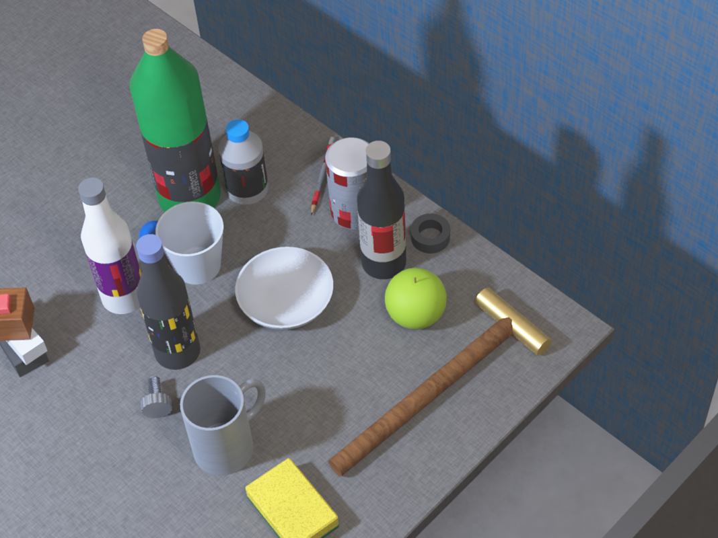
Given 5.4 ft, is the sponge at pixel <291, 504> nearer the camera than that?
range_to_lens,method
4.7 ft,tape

Yes.

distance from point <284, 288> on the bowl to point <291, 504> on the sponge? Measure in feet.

0.9 ft

